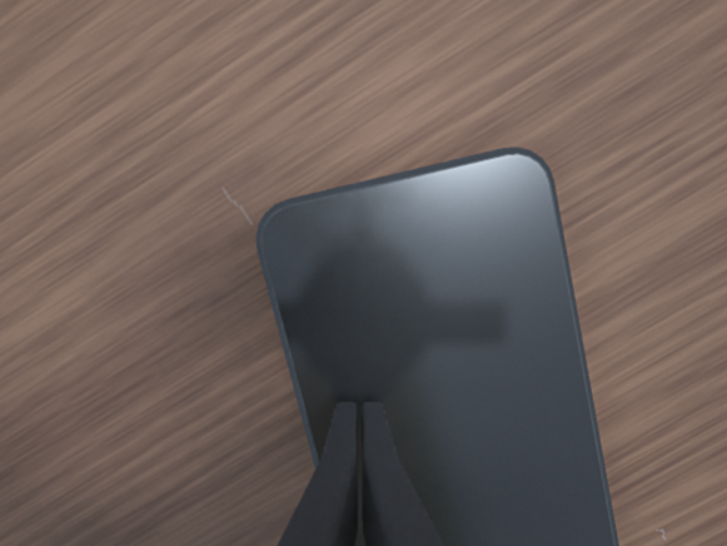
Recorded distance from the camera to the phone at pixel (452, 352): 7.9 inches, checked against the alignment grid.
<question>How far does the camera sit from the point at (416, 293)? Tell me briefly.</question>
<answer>7.8 inches from the camera.</answer>
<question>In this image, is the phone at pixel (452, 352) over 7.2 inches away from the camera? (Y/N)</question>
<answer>Y.</answer>
